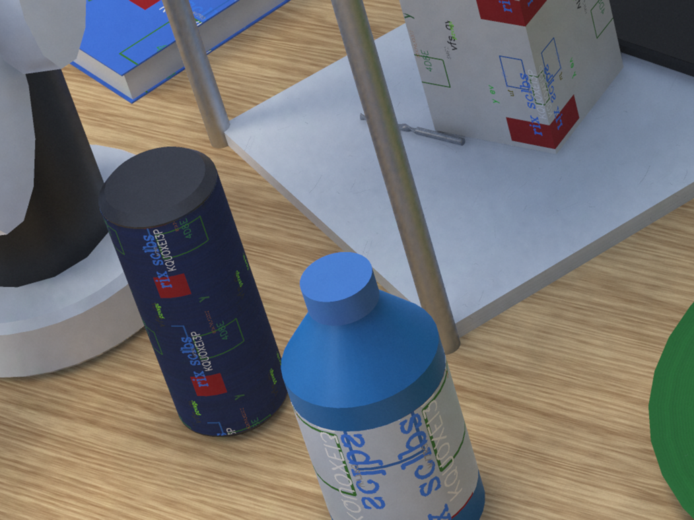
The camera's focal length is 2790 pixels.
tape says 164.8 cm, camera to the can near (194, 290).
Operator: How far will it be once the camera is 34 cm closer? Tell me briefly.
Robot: It works out to 130.8 cm.
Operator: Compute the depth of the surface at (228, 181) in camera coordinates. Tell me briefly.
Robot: The camera sees the surface at (228, 181) at a depth of 193 cm.
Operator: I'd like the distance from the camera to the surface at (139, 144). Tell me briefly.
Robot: In camera coordinates, the surface at (139, 144) has a depth of 198.8 cm.
